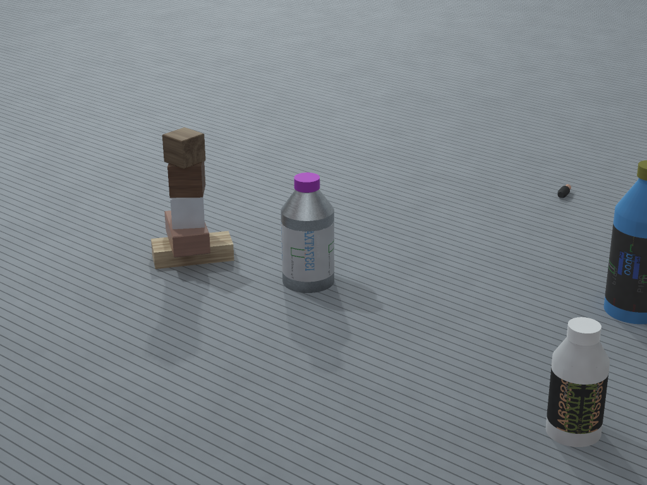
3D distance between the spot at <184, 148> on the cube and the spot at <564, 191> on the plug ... 56.2 cm.
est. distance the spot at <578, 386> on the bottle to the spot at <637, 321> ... 26.7 cm.
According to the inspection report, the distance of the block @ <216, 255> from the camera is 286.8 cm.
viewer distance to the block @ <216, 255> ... 286.8 cm.
